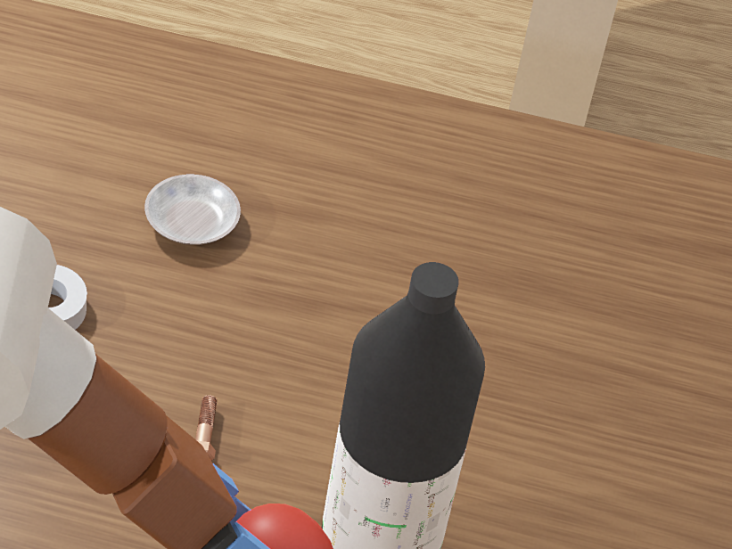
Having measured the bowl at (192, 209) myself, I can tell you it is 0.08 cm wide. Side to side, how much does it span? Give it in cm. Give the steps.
0.08 cm can't be right, so I'll go by the picture.
Distance: about 178.3 cm
Edge pixels: (145, 209), (240, 209)
Apparent size = 240 - 145 = 95 px
Focal length: about 2130 px
Physical size = distance * apparent size / focal length = 178.3 * 95 / 2130 = 8.0 cm
